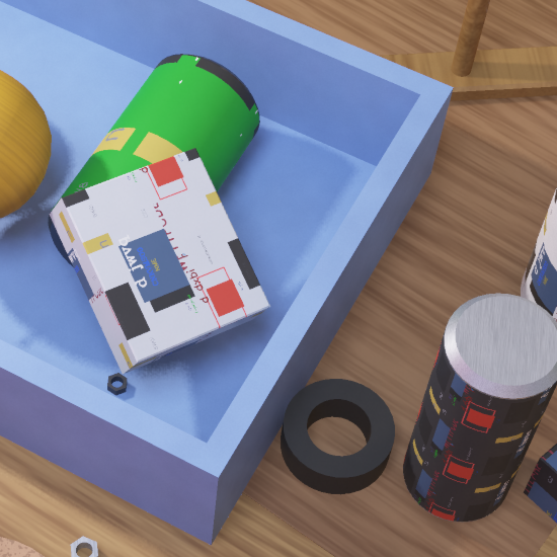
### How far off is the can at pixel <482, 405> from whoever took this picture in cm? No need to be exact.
71

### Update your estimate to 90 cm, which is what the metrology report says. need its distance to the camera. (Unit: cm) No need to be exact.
90

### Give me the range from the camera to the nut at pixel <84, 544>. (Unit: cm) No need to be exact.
102

